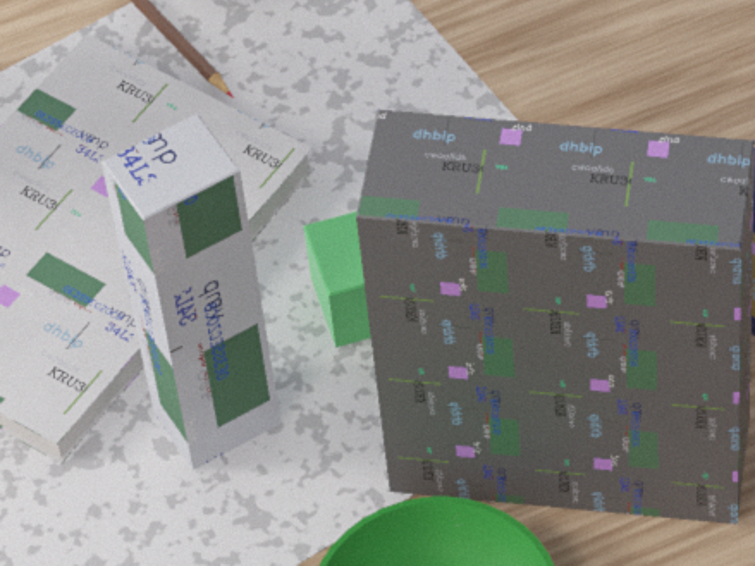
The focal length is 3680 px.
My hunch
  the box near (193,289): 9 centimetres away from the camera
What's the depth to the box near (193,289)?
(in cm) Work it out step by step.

True span ≈ 5.9 cm
Opposite edges: (131, 305), (257, 278)
Span in the image = √((257 − 131)² + (305 − 278)²) = 129 px
Distance = focal length × true span / span in the image = 3680 × 5.9 / 129 = 168.3 cm
